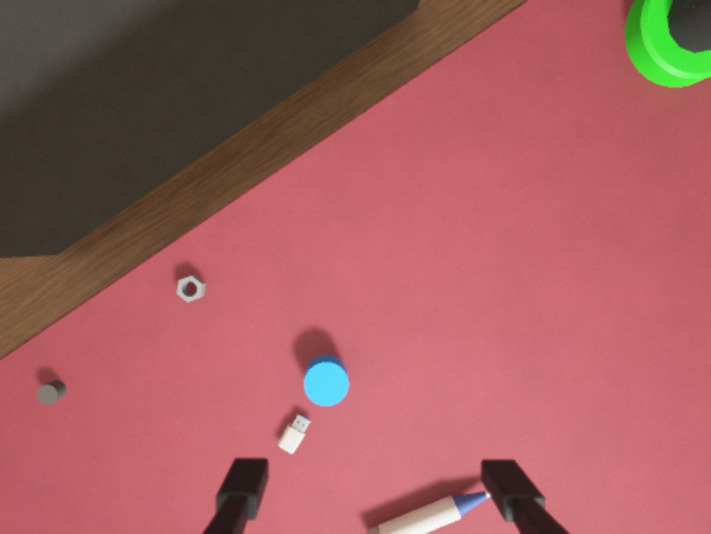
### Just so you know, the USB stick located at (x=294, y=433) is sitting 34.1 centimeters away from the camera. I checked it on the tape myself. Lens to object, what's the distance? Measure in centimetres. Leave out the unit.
34.1

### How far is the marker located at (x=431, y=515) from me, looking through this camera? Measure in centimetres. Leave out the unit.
34.7

